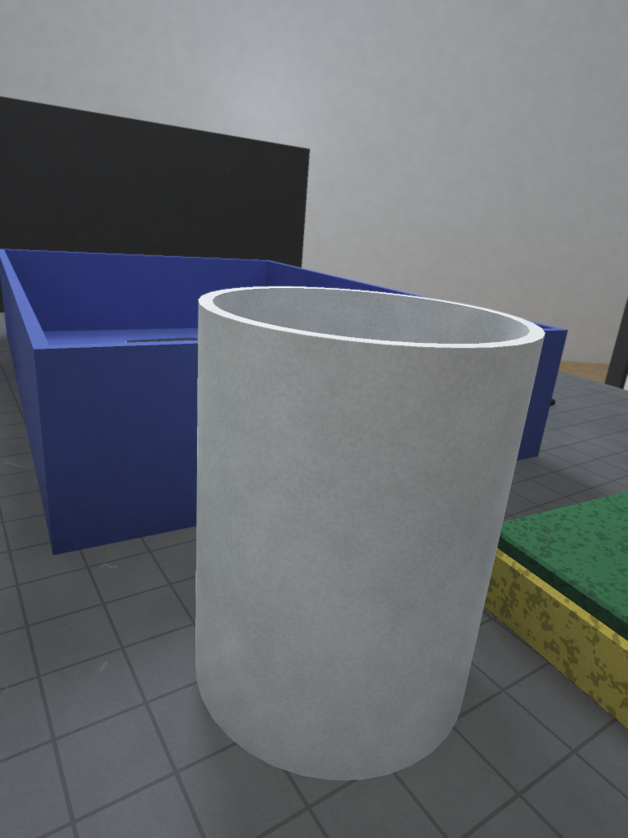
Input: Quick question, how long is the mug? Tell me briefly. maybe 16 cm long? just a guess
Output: Looks like 12.6 cm.
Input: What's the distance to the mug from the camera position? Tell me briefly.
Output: About 10.2 cm.
